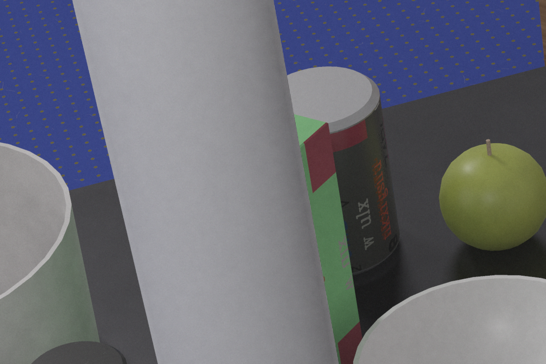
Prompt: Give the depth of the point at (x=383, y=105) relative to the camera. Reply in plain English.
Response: About 3.27 metres from the camera.

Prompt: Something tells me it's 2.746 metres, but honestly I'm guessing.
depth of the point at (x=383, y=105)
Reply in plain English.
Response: 3.27 metres from the camera.

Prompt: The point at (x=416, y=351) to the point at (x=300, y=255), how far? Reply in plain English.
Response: roughly 0.348 metres

